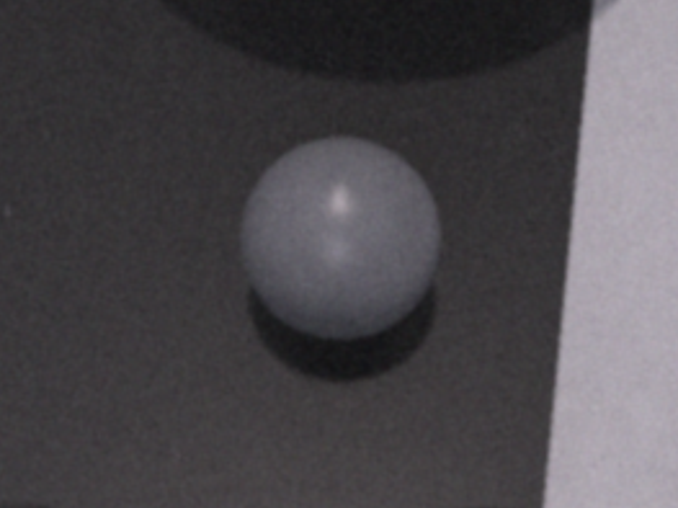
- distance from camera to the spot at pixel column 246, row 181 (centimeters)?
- Roughly 25.7 cm.
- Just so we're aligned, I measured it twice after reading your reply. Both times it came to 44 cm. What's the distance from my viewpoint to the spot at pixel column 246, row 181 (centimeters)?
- That's 44 cm.
